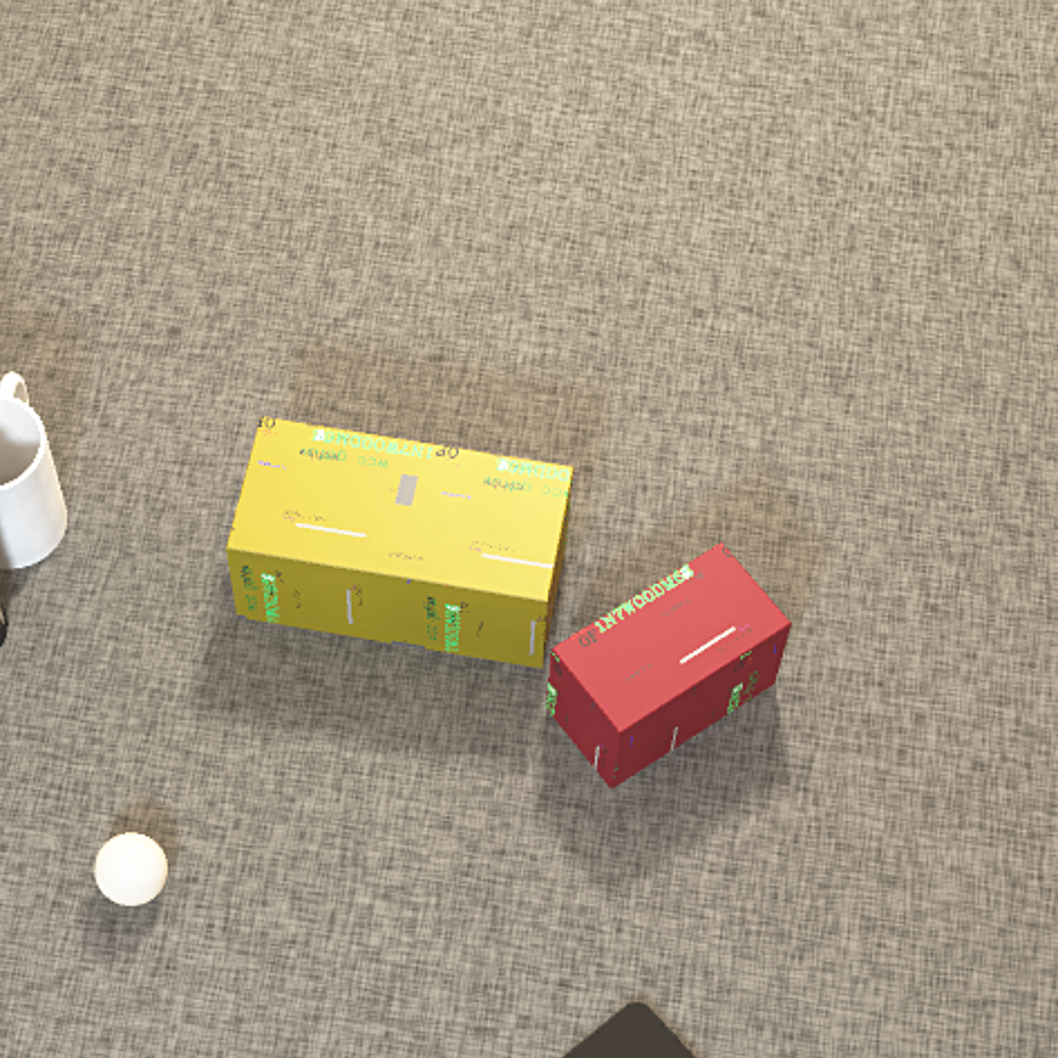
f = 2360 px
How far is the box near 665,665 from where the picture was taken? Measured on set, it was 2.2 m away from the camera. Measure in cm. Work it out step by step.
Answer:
Depth ≈ 220.0 cm (as stated)
Answer: 220.0 cm
